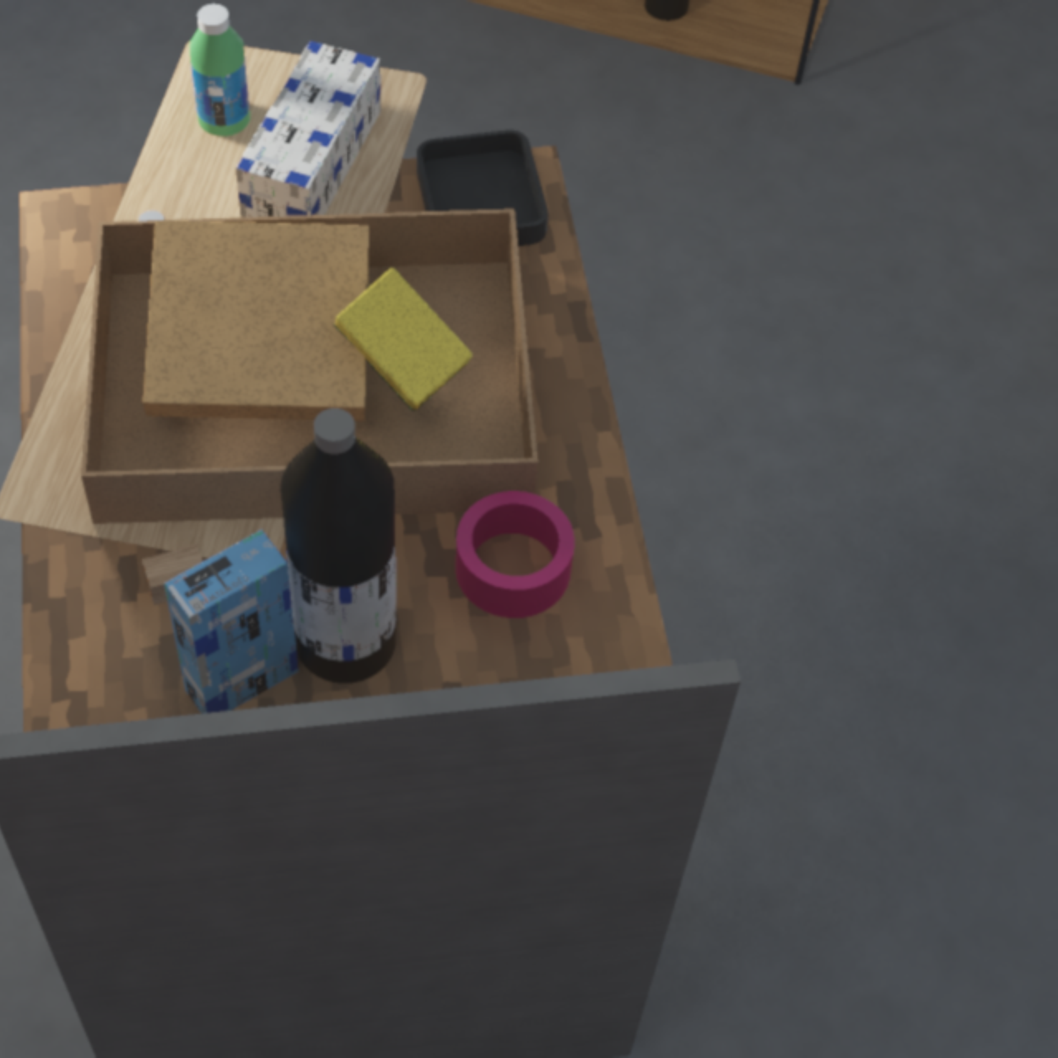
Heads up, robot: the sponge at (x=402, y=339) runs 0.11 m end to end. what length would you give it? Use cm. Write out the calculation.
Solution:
Actual span ~ 11.0 cm (your figure)
No estimate is needed, so the answer is 11.0 cm.
